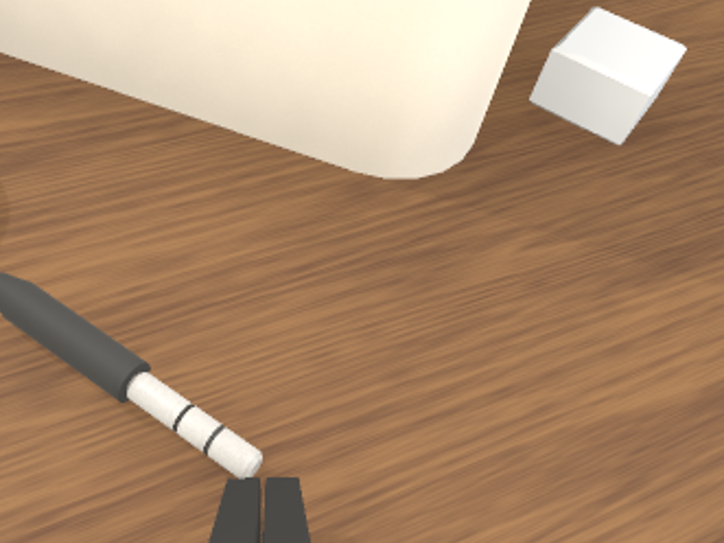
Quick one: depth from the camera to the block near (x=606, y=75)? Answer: 207 millimetres
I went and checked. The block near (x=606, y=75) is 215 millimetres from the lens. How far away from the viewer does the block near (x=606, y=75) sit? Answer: 215 millimetres
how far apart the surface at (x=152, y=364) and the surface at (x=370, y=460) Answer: 51 millimetres
